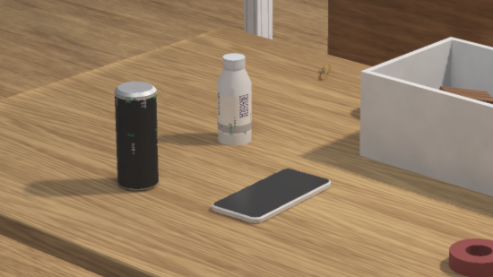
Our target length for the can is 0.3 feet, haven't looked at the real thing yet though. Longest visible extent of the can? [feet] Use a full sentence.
The span of the can along its longest direction is 0.5 feet.

